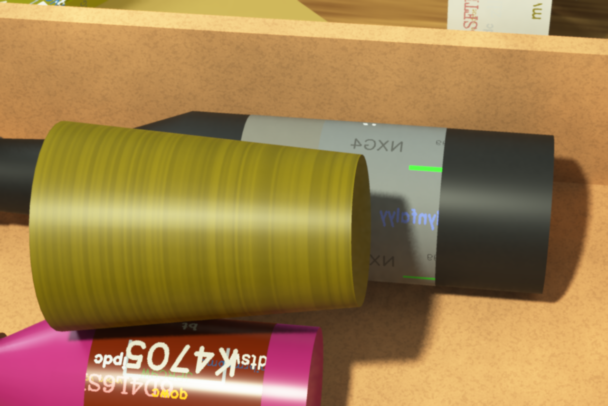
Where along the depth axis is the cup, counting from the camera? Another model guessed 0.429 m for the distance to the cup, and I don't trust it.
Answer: Approx. 0.497 m.
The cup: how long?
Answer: Approx. 0.113 m.
